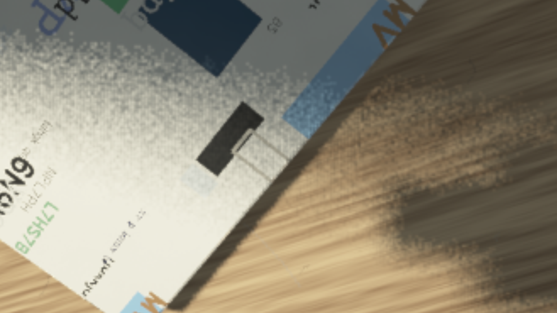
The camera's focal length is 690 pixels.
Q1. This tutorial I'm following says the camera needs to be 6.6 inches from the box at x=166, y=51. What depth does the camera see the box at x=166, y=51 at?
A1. 7.9 inches

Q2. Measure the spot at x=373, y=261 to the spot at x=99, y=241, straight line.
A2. 3.6 inches

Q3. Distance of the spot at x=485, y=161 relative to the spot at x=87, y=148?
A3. 5 inches

